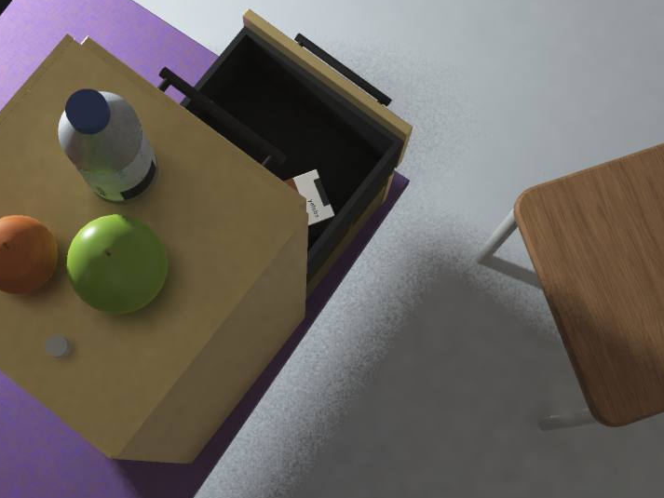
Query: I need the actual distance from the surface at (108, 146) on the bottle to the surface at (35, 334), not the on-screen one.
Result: 192 millimetres
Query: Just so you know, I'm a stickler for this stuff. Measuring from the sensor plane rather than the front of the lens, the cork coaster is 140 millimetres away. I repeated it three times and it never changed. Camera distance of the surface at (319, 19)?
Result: 2421 millimetres
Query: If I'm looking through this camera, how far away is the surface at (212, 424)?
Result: 1353 millimetres
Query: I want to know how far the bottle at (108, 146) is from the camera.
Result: 772 millimetres
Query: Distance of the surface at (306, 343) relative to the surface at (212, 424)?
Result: 918 millimetres
